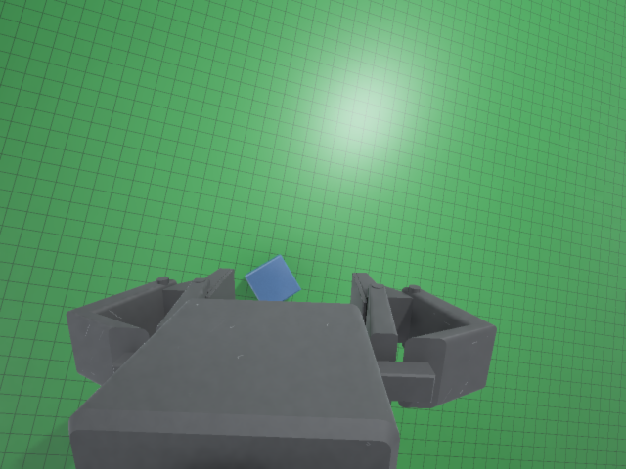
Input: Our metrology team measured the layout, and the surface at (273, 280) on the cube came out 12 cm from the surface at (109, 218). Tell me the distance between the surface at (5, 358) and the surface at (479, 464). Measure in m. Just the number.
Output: 0.348
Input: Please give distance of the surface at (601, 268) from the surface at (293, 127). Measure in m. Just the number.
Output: 0.311
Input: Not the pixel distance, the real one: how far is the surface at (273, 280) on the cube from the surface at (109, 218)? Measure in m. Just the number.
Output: 0.12
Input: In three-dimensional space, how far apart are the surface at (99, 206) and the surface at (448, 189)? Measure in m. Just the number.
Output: 0.265
